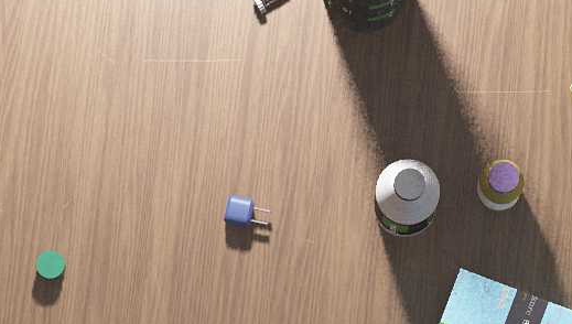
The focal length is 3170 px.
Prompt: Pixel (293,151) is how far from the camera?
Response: approximately 318 cm

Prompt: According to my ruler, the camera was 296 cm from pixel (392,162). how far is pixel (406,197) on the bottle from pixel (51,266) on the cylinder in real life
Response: approximately 35 cm

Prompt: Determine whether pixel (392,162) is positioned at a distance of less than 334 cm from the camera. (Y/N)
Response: Y

